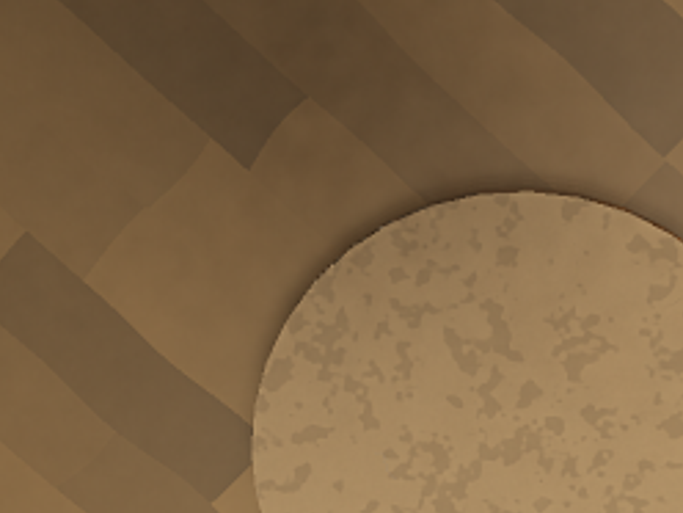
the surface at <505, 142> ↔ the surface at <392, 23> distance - 2.6 cm
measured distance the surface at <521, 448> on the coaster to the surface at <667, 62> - 6.7 cm
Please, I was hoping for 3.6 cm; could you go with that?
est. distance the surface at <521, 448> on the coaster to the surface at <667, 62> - 6.7 cm
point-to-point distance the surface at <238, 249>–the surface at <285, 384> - 2.3 cm
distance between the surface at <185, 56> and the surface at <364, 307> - 4.9 cm
